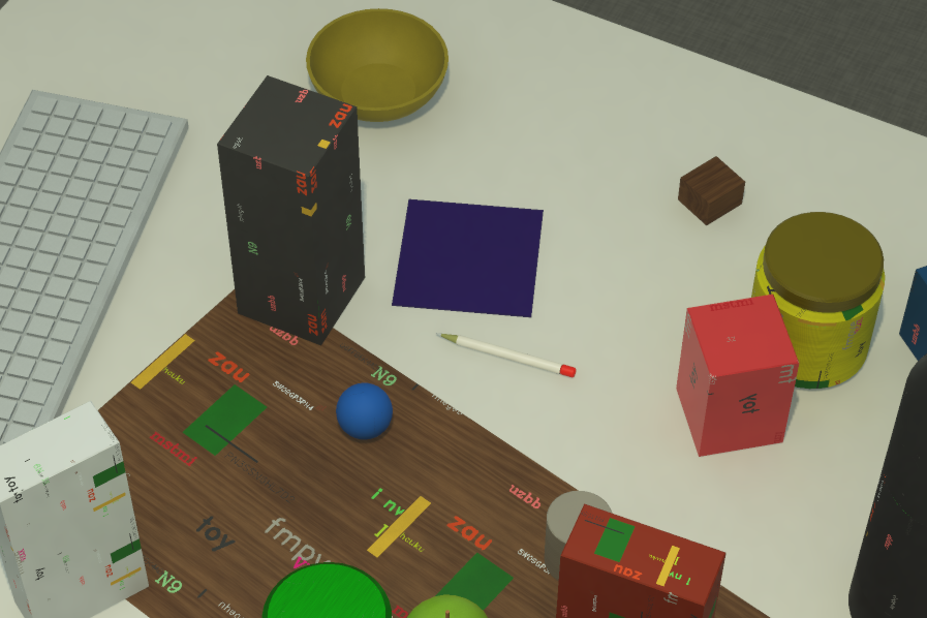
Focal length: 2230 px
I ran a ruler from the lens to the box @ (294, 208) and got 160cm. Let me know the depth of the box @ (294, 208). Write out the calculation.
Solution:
Depth = 160.0 cm (from the question)
There's nothing to calculate: the depth is 160.0 cm.
